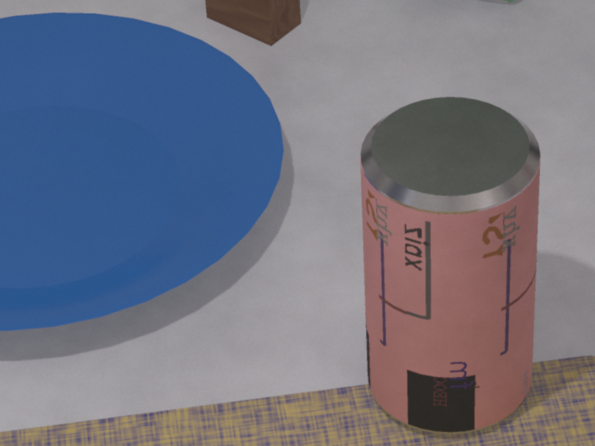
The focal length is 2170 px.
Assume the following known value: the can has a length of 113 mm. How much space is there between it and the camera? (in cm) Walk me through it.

True size ≈ 11.3 cm (given)
Endpoints: (450, 97), (450, 433)
Size in the image = 433 - 97 = 336 px
Depth = focal length * true size / size in the image = 2170 * 11.3 / 336 = 73.0 cm
